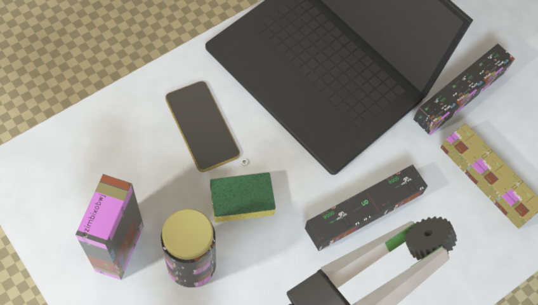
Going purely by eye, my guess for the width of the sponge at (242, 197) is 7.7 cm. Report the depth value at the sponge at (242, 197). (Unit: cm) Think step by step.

Actual span ≈ 9.4 cm
Endpoints: (212, 201), (272, 193)
Apparent span = √((272 − 212)² + (201 − 193)²) = 61 px
Focal length ≈ 770 px
Distance = focal length × actual span / apparent span = 770 × 9.4 / 61 = 118.7 cm
